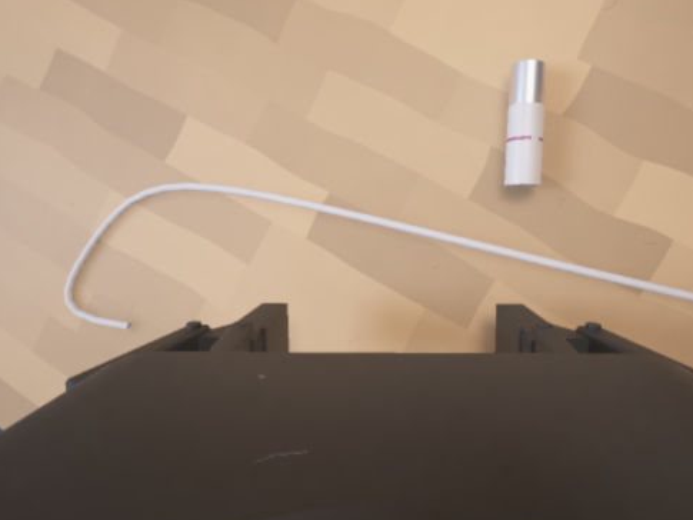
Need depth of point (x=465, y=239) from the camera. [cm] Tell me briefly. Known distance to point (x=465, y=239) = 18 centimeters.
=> 18 centimeters, as you mentioned.
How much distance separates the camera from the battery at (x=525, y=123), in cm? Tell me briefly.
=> The depth is 16 centimeters.
